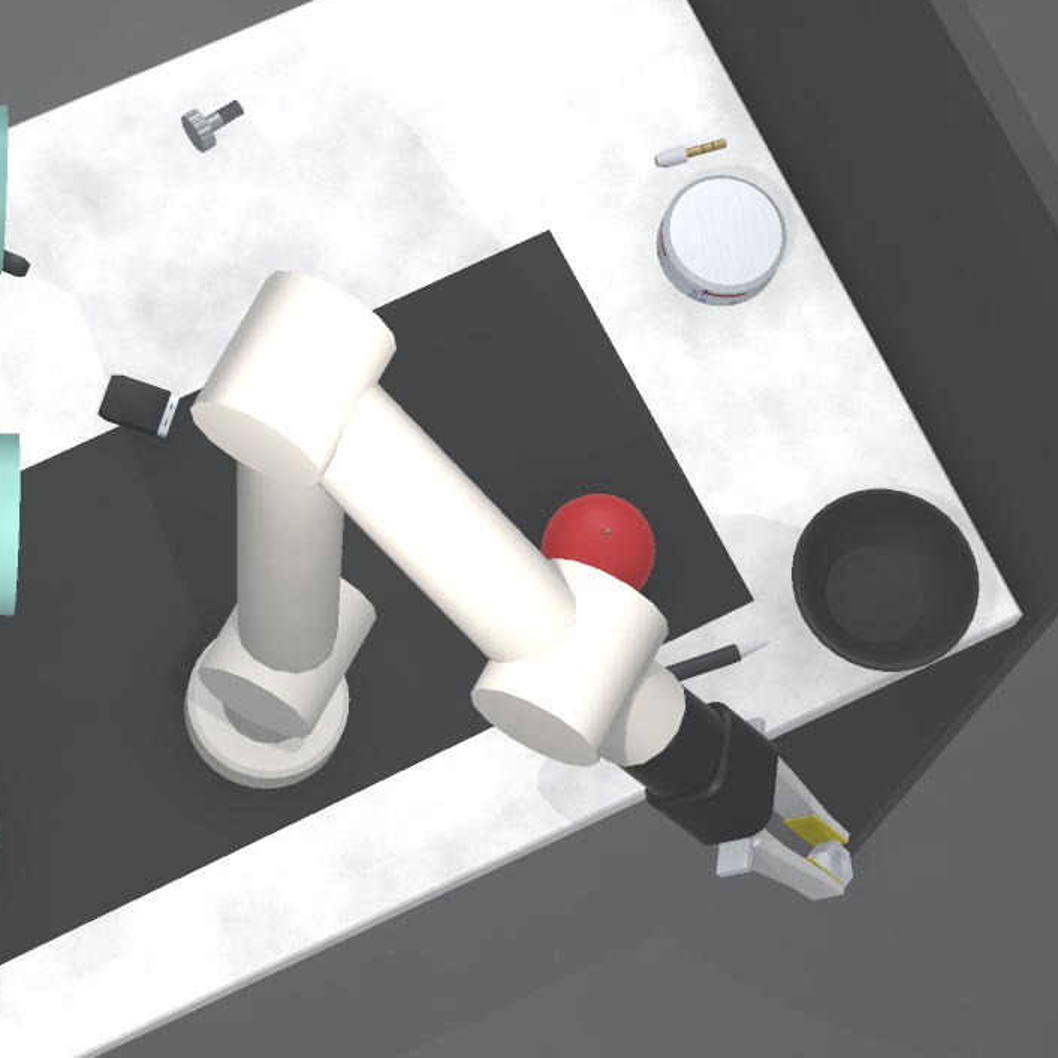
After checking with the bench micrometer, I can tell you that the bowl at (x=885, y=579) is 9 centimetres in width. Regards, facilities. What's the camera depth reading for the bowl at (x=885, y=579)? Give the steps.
Physical span ≈ 9.0 cm (from the question)
Edge pixels: (792, 580), (977, 580)
Span in pixels = 977 − 792 = 185 px
Focal length ≈ 5060 px
Depth = focal length × physical span / span in pixels = 5060 × 9.0 / 185 = 246.2 cm
